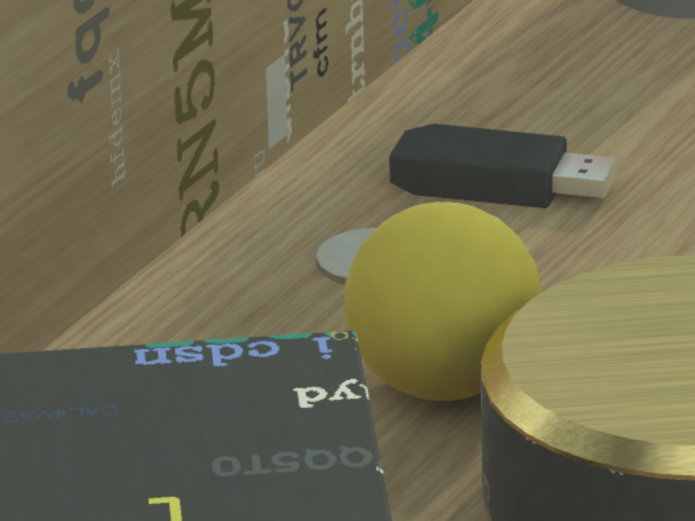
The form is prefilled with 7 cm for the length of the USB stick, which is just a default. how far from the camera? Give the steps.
Physical span ≈ 5.0 cm
Opposite edges: (389, 155), (614, 178)
Span in pixels = √((614 - 389)² + (178 - 155)²) = 226 px
Focal length ≈ 4490 px
Depth = focal length · physical span / span in pixels = 4490 · 5.0 / 226 = 99.3 cm
